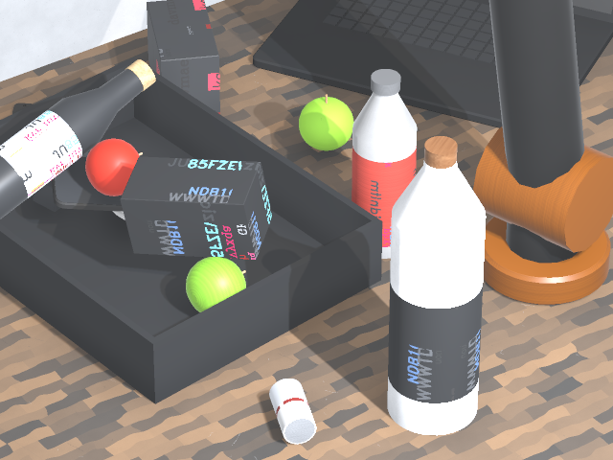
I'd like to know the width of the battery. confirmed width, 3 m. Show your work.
3 m can't be right, so I'll go by the picture.
Distance from the camera ~ 303.5 cm
Edge pixels: (277, 416), (309, 405)
Apparent span = sqrt((309 - 277)**2 + (416 - 405)**2) = 34 px
Focal length ~ 3160 px
True span = distance from the camera * apparent span / focal length = 303.5 * 34 / 3160 = 3.3 cm
